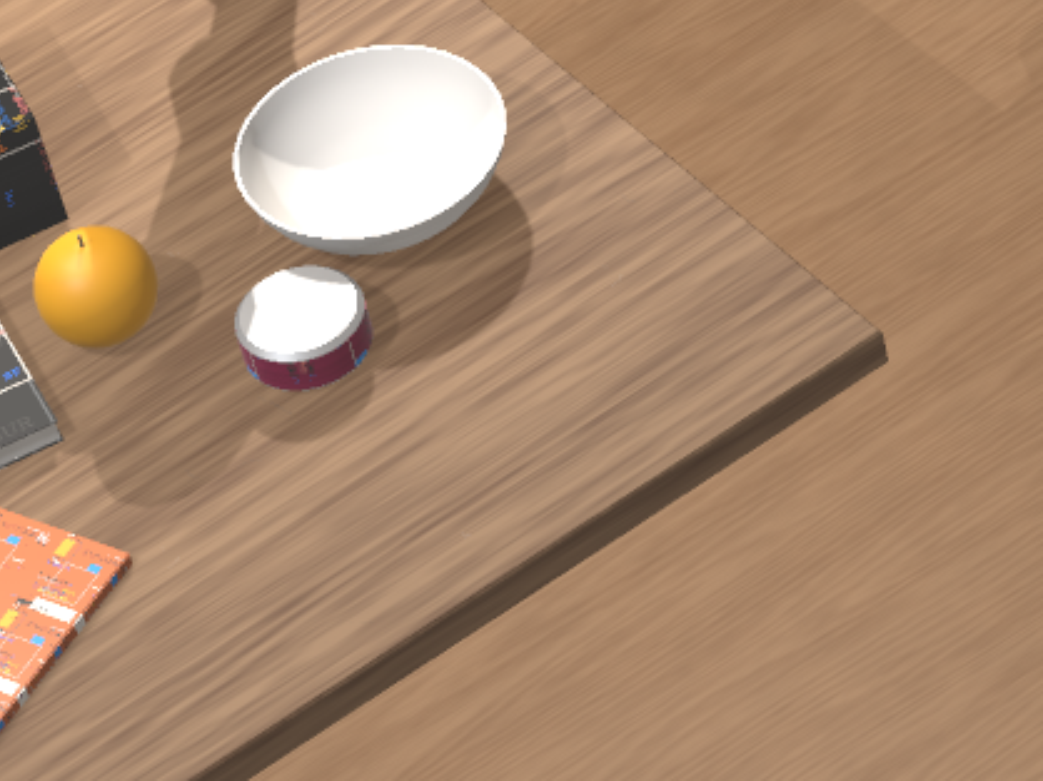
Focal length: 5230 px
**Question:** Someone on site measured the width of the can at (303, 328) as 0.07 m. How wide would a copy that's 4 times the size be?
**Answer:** That comes to 0.28 m.

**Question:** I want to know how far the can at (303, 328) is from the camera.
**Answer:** 2.77 m.

